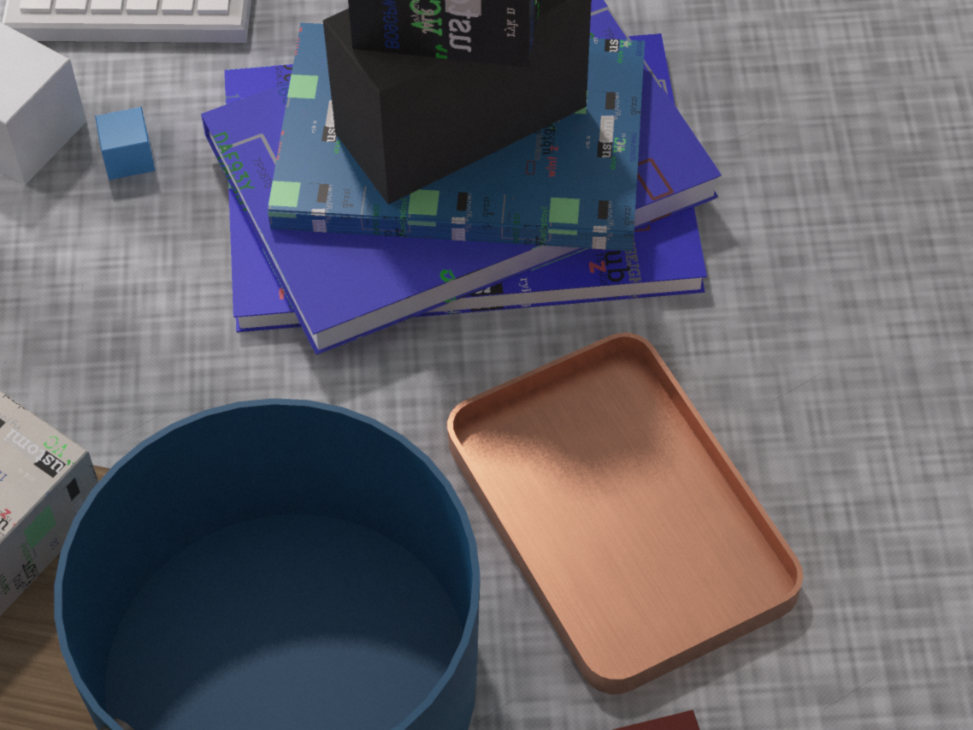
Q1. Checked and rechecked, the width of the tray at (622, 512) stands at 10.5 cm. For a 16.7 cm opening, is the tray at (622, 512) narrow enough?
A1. yes

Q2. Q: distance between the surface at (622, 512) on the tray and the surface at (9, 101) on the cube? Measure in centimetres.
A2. 34.4 cm

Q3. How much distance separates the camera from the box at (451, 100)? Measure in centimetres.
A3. 90.1 cm

